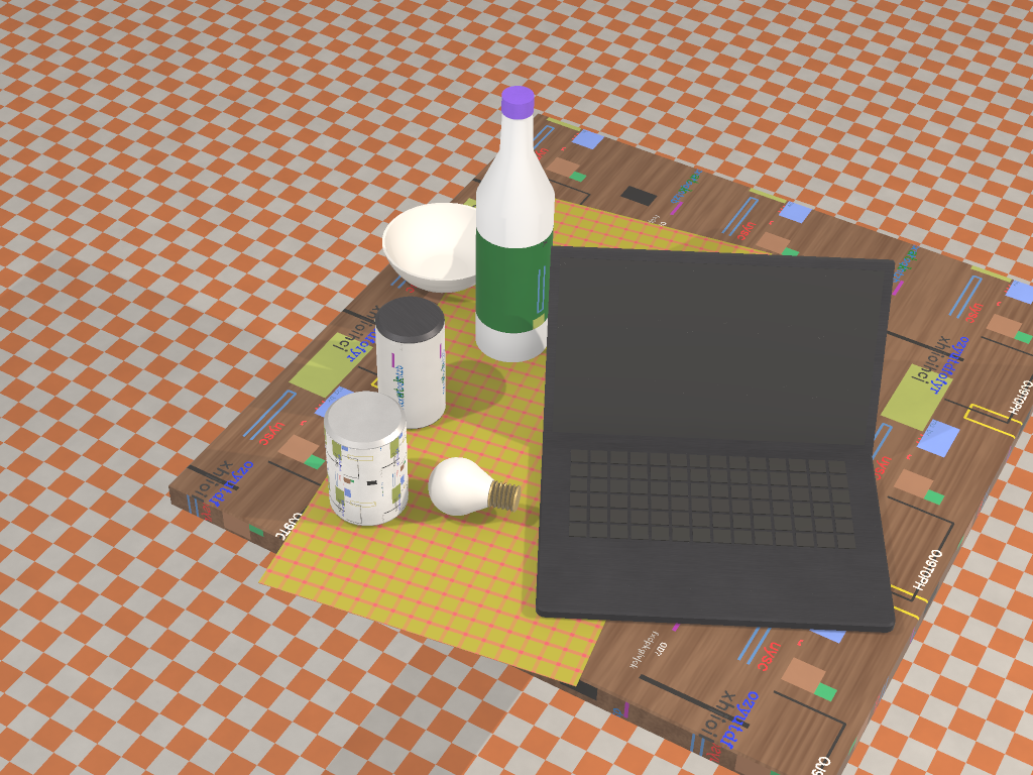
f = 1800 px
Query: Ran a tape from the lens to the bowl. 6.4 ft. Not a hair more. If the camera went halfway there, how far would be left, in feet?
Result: That would be 3.2 ft.
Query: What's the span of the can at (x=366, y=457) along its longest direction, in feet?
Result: 0.4 ft end to end.
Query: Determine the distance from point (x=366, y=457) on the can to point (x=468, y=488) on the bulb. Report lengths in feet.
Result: 0.3 ft
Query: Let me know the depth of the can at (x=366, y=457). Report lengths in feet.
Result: The camera is 5.2 ft from the can at (x=366, y=457).
